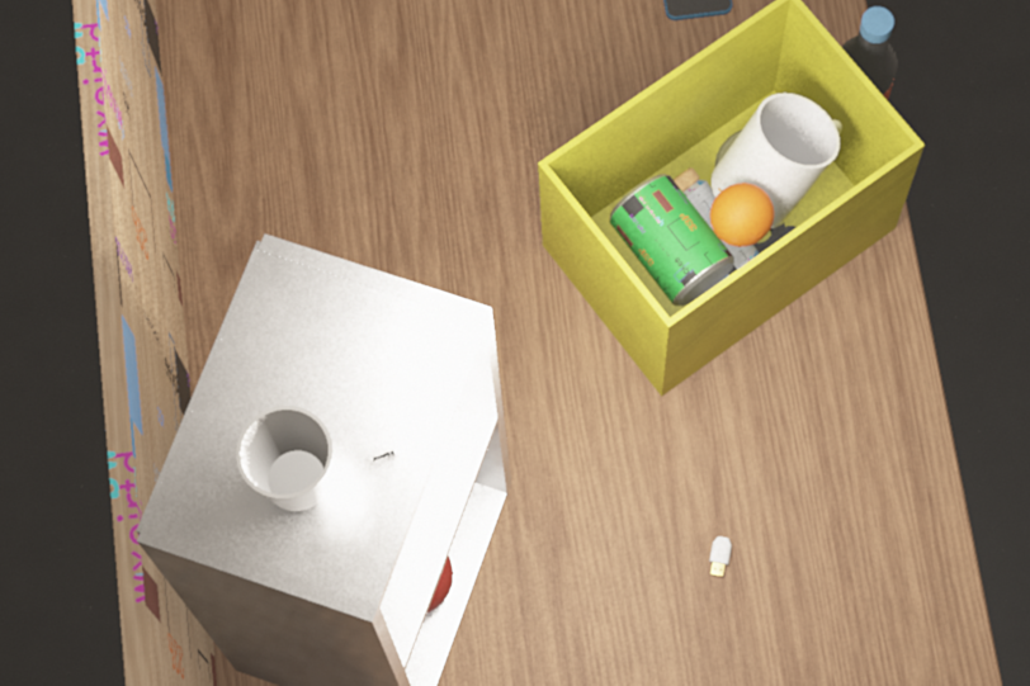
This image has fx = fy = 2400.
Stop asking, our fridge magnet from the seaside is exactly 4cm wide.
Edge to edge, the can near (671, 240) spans 7cm.
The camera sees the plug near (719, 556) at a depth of 232cm.
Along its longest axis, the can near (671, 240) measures 12cm.
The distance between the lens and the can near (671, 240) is 226cm.
